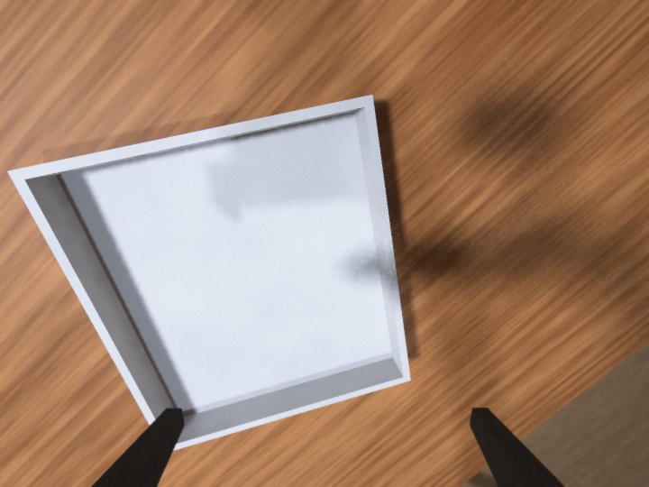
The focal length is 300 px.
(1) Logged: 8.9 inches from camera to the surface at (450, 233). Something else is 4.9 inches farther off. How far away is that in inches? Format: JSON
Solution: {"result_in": 13.8}
